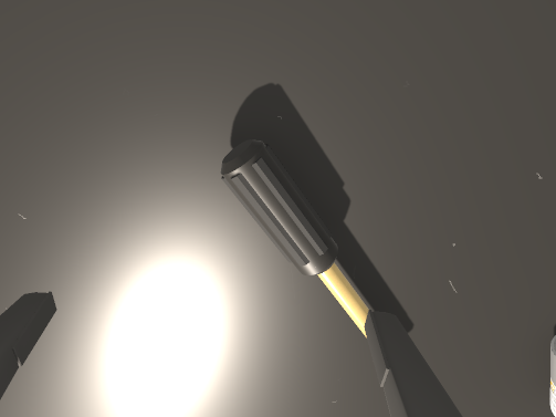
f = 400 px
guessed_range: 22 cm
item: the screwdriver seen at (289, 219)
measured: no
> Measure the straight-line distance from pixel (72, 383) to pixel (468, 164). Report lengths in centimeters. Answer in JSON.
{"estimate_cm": 24.2}
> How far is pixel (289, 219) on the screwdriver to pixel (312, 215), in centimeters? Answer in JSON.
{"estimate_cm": 1.2}
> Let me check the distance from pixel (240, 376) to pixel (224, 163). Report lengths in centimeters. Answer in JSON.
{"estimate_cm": 13.8}
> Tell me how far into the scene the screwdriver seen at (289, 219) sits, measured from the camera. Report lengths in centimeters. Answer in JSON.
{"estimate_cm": 15.6}
